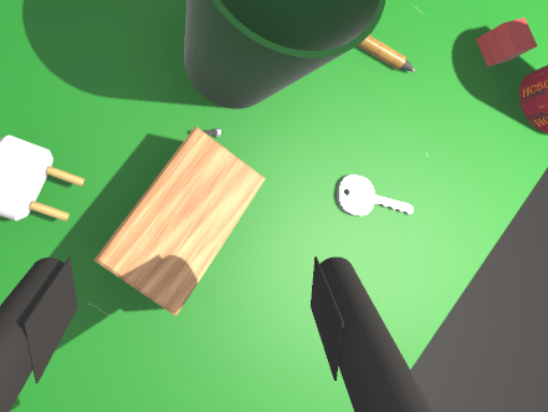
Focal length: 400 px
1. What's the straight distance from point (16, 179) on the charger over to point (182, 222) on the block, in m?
0.08
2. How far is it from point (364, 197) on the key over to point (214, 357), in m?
0.134
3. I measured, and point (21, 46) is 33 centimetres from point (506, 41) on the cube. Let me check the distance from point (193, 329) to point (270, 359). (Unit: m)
0.048
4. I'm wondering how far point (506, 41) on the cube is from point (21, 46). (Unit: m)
0.33
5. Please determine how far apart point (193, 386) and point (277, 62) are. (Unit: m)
0.169
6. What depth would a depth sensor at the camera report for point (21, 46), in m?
0.201
